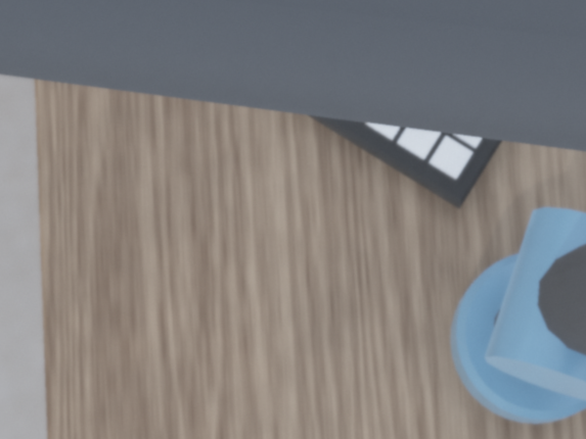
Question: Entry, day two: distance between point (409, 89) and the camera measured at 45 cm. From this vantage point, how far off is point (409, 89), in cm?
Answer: The depth is 45 cm.

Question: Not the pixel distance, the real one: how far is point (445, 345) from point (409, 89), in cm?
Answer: 54.3 cm

